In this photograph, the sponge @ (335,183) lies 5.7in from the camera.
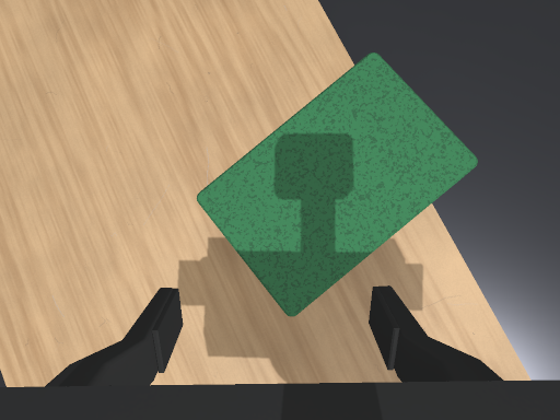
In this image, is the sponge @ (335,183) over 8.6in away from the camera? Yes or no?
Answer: no
